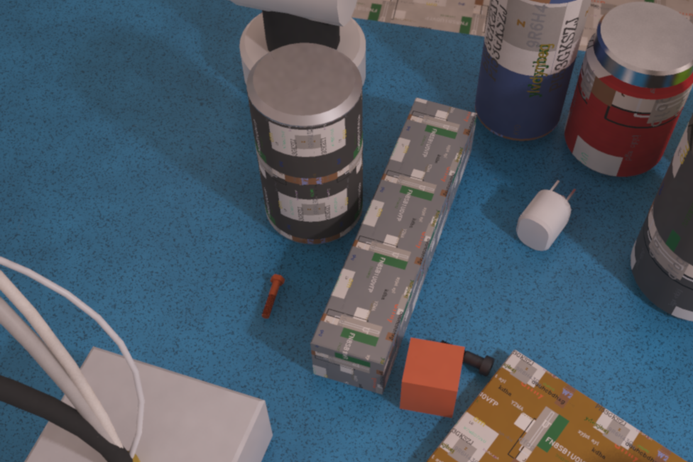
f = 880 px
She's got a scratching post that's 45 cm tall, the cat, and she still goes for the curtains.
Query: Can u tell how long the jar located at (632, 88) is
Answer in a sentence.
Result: It comes to about 11.7 cm.
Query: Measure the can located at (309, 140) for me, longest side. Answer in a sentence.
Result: I'd say 13.1 cm.
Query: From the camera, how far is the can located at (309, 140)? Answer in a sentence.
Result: That's 49.9 cm.
